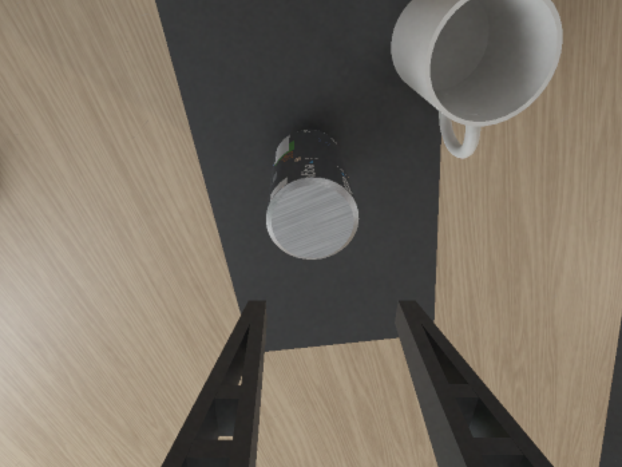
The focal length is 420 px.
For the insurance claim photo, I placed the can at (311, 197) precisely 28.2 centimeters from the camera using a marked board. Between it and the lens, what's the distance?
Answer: 28.2 centimeters
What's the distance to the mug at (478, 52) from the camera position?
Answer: 35.1 centimeters
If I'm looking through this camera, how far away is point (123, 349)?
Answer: 51.4 centimeters
